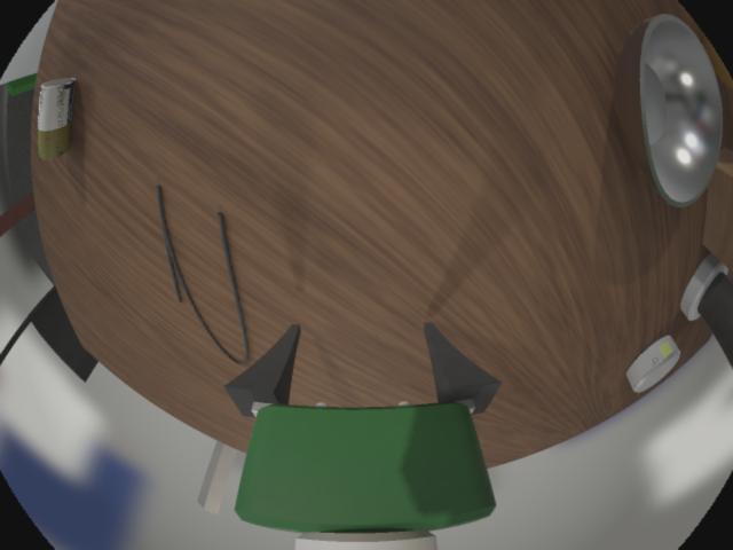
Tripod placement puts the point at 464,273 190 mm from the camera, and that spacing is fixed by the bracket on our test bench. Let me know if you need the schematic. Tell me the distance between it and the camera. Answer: 190 mm.
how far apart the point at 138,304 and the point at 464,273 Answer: 415 mm.
